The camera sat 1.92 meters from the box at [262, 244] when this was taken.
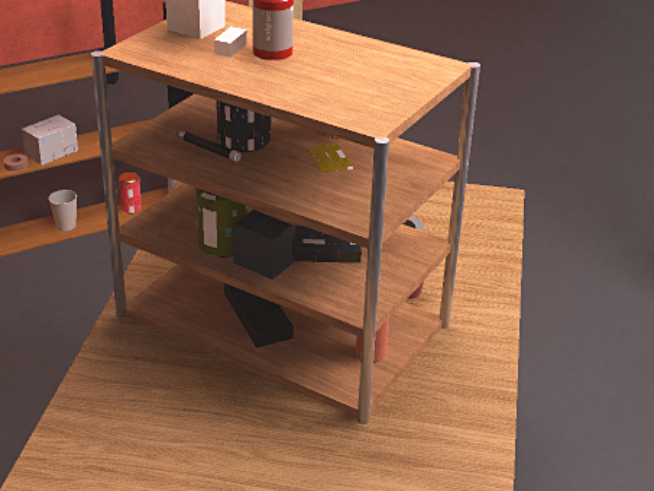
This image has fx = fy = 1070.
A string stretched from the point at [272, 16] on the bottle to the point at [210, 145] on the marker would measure 0.27 meters.
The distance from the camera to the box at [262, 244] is 1.92 meters.
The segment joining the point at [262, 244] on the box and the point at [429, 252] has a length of 0.33 meters.
